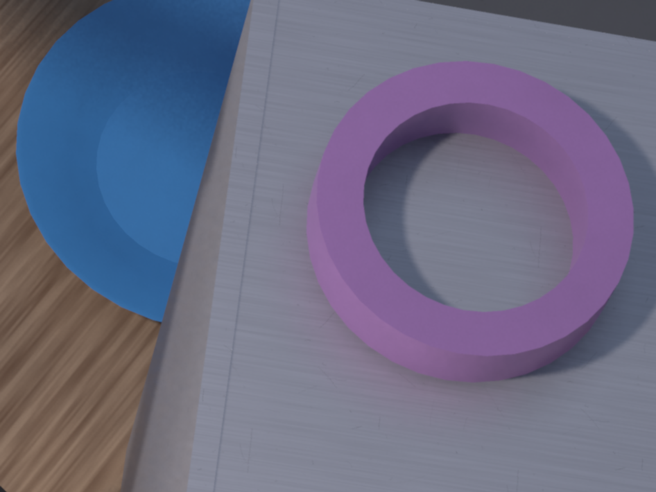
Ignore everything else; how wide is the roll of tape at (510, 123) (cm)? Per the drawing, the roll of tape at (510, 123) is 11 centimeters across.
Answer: 11 centimeters
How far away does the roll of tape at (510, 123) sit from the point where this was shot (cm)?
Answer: 122.3 centimeters
